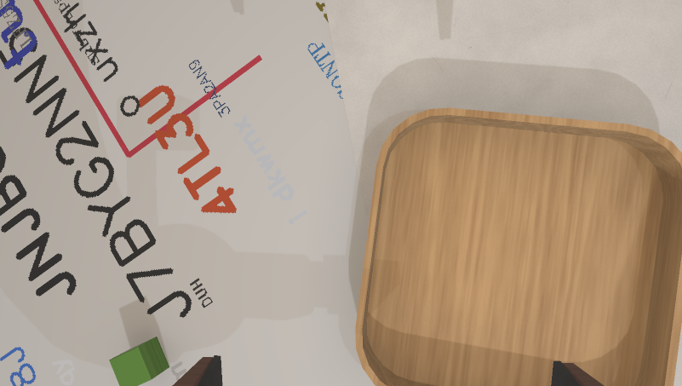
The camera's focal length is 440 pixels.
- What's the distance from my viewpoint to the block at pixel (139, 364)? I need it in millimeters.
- 247 mm.
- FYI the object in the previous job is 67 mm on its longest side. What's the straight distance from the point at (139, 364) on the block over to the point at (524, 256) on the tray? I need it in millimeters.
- 218 mm.
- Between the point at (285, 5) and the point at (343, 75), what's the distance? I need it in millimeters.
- 55 mm.
